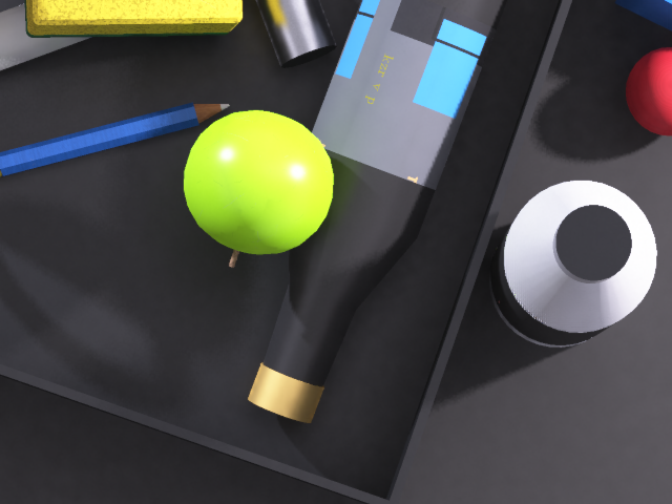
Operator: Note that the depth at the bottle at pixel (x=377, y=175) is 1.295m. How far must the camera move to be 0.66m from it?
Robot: 0.635m
